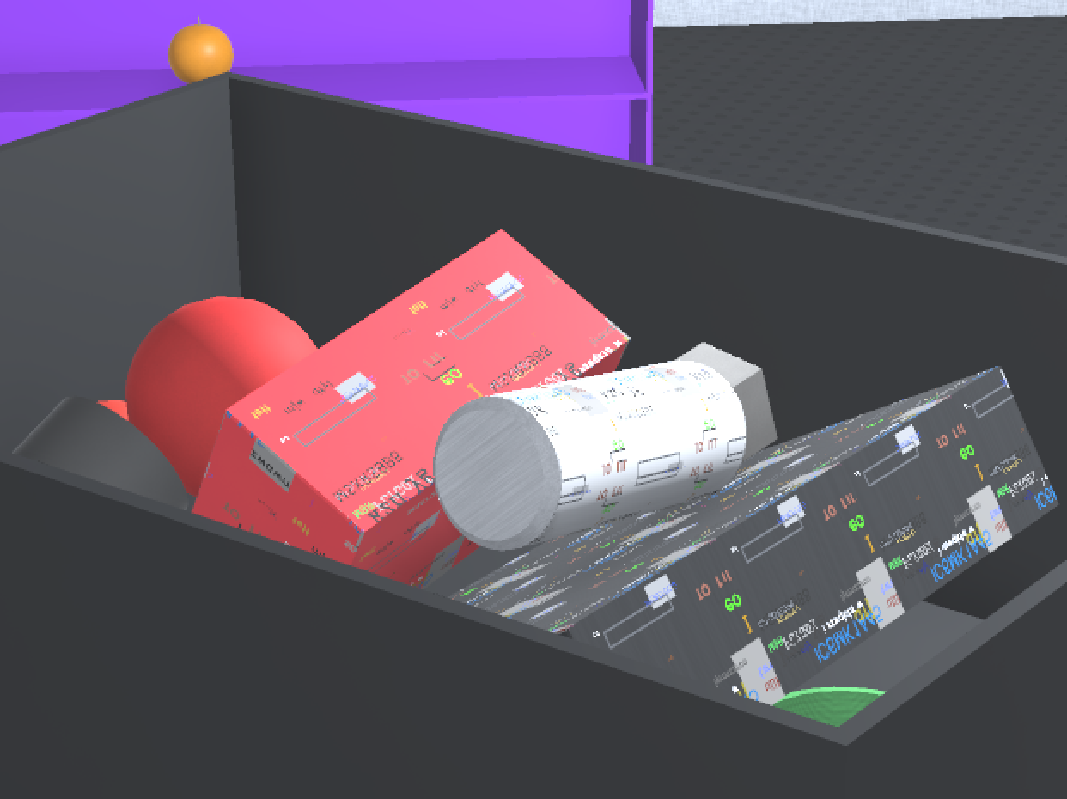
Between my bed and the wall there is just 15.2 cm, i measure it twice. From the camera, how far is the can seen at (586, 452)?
About 98.3 cm.
